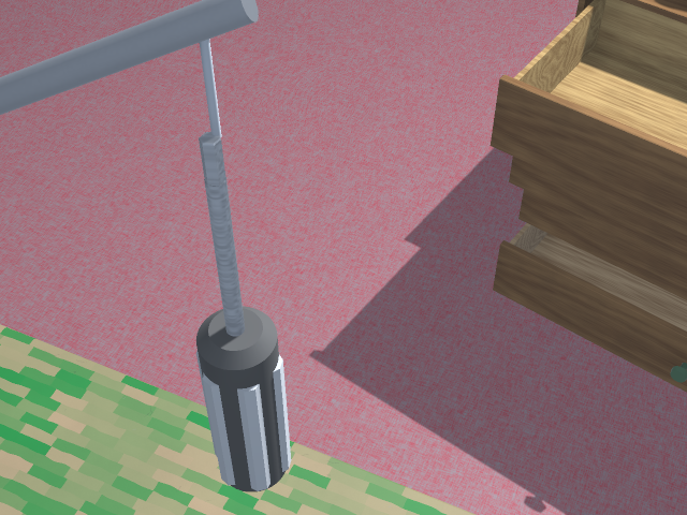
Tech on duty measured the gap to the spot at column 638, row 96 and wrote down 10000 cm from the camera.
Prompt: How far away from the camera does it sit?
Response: I think there's been a mix-up: it looks like 147.8 cm, not 10000 cm.

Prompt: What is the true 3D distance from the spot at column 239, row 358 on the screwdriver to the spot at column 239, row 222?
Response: 186.5 cm

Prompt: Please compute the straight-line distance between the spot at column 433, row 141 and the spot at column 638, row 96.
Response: 79.3 cm

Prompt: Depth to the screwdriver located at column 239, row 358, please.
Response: 21.2 cm

